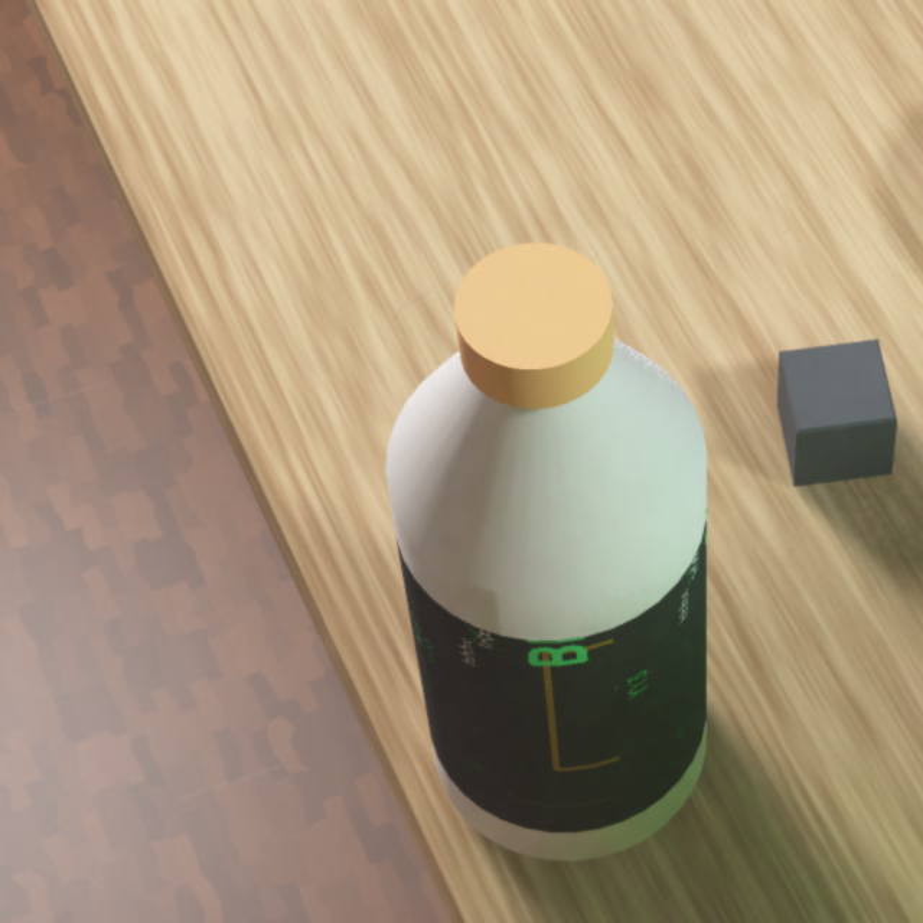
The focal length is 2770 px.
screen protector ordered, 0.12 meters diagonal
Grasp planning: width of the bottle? 0.064 meters
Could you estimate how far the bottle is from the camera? 0.548 meters
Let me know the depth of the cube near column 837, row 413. 0.691 meters
